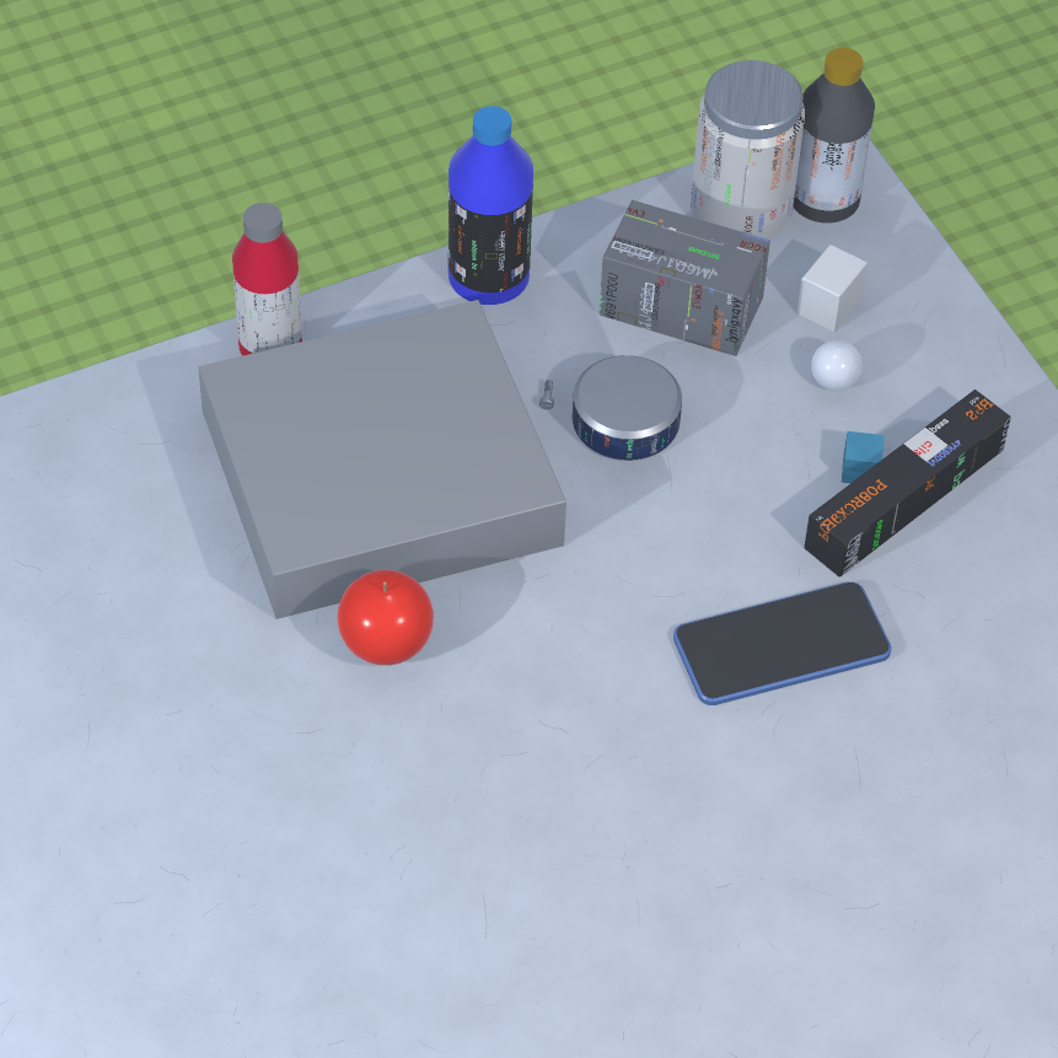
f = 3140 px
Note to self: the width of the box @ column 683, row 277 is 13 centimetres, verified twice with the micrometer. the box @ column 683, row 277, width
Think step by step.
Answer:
Actual size = 13.0 cm (given)
Answer: 13.0 cm
